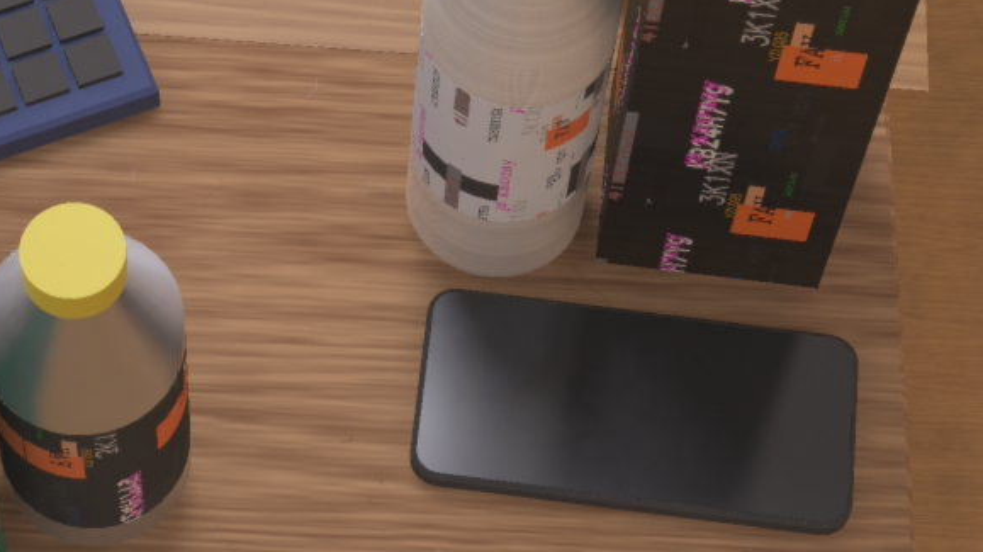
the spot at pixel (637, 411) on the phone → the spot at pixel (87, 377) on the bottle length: 204mm.
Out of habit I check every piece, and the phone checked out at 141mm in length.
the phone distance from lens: 982mm.
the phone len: 141mm.
